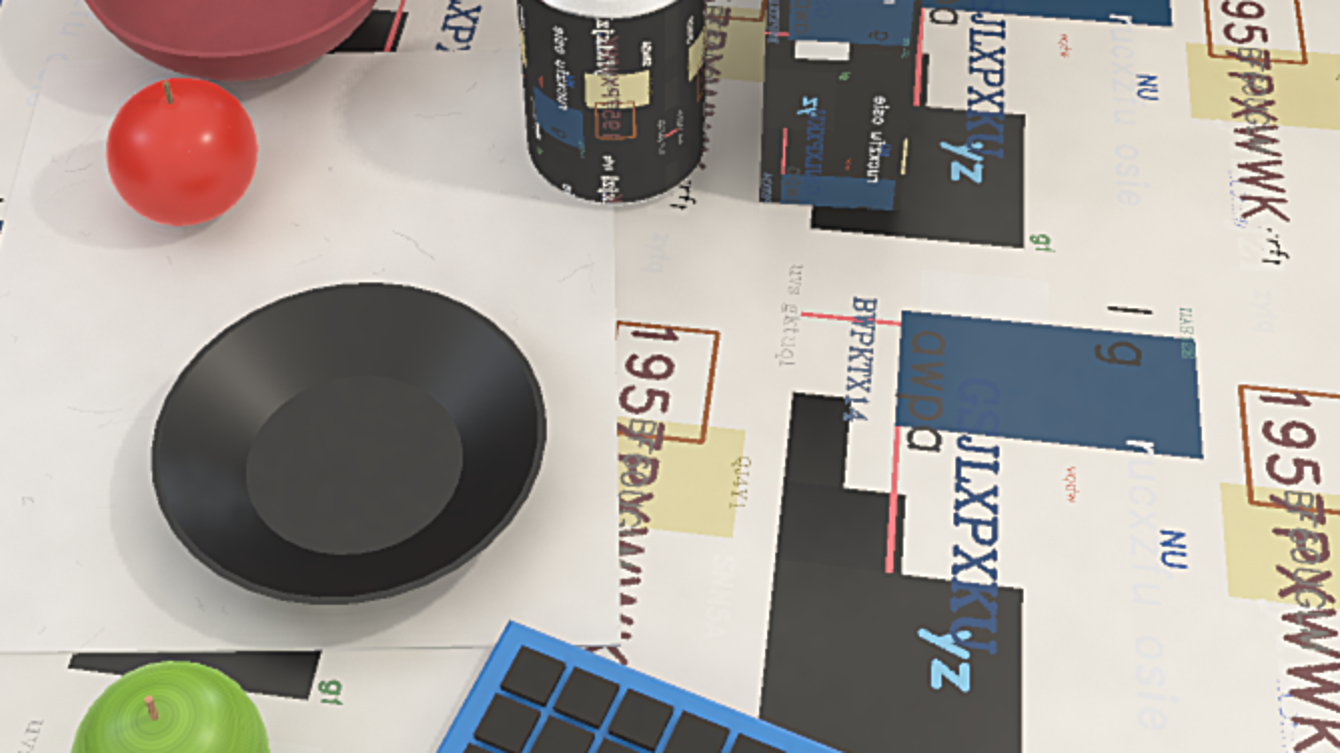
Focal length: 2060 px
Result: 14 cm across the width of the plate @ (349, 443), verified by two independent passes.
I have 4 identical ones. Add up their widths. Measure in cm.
It works out to 56 cm.
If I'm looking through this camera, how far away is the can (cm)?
It's 77.1 cm away.
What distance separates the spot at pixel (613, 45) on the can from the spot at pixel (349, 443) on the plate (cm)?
I get 17.6 cm.
